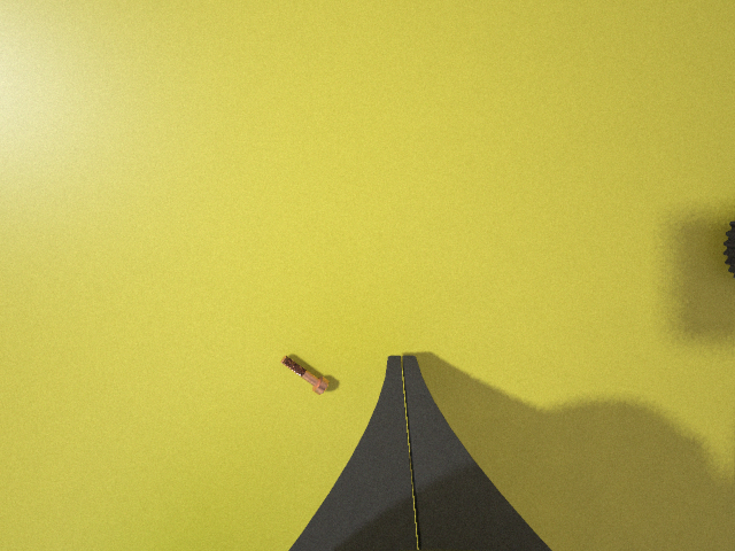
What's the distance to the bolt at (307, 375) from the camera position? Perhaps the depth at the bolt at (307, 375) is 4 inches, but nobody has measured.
5 inches

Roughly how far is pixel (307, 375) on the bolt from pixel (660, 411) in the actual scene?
6 inches

